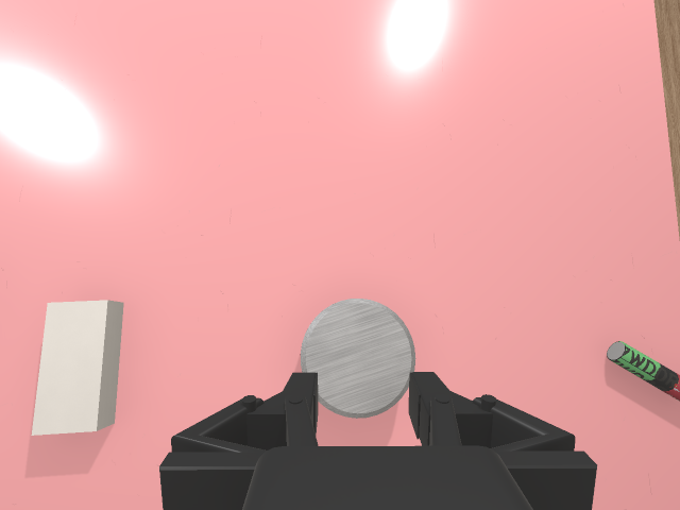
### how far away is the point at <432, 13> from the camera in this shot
0.369m

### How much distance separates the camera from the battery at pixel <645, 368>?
0.284m

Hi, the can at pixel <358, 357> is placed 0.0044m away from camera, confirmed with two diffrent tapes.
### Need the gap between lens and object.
That 0.0044m doesn't fit this picture. I'd estimate 0.259m.

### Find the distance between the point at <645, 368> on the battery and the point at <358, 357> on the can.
0.231m

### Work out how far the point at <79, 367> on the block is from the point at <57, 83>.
0.261m

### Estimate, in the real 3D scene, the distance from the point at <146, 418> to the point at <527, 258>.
0.341m

